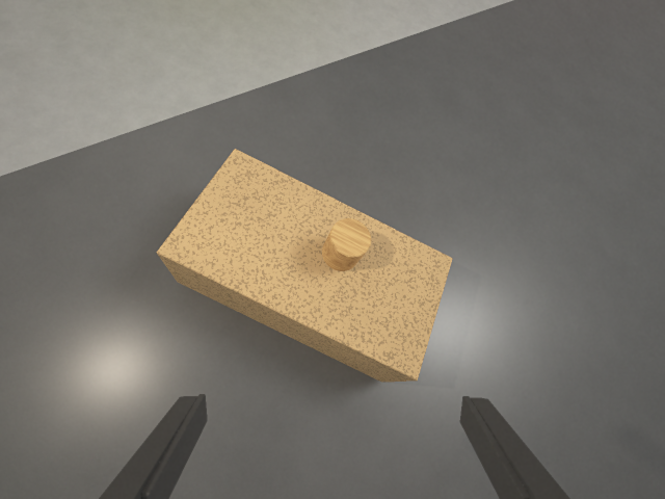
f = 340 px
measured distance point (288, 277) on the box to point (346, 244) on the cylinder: 60 mm
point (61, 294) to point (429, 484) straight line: 409 mm
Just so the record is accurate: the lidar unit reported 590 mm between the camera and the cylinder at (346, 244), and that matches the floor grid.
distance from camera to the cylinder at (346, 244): 590 mm
